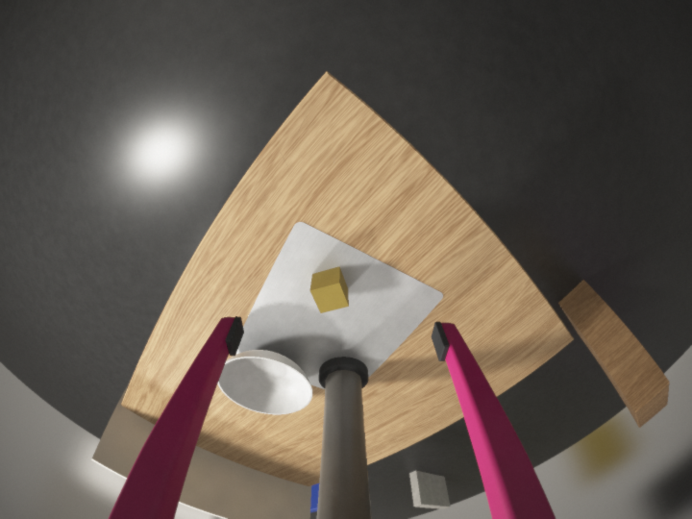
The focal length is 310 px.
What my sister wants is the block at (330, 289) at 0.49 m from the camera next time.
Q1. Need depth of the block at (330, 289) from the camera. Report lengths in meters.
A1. 0.398 m

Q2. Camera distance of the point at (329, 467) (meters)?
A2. 0.335 m

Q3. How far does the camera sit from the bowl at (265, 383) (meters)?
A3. 0.552 m

